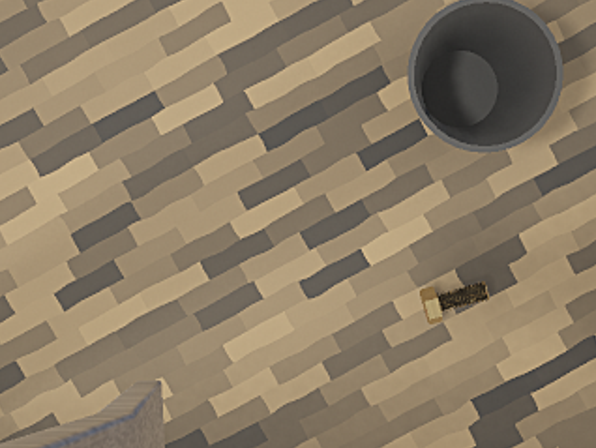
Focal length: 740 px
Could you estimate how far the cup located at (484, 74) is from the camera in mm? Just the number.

417

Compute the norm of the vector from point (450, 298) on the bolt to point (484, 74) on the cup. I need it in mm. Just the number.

131

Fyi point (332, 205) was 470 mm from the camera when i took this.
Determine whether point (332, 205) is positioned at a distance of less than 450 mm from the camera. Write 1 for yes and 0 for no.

0

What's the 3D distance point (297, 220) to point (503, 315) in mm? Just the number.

145

